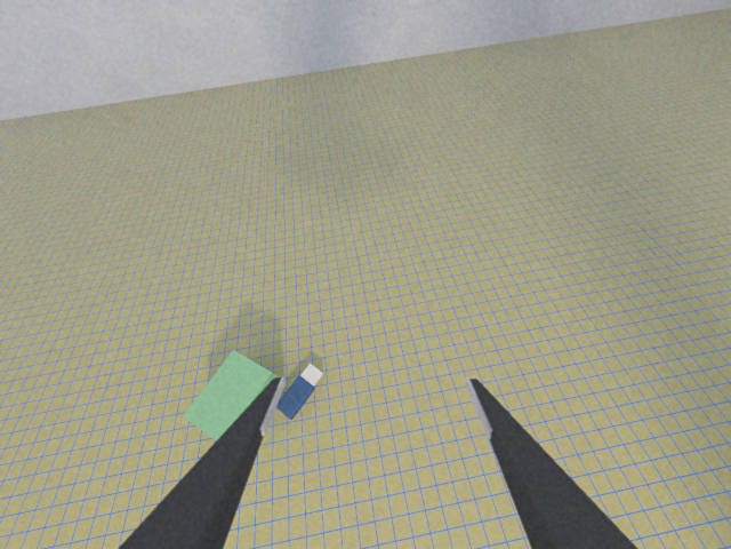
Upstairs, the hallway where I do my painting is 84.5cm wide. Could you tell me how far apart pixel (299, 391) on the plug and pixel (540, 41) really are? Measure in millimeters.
Going straight from pixel (299, 391) on the plug to pixel (540, 41) covers 927 mm.

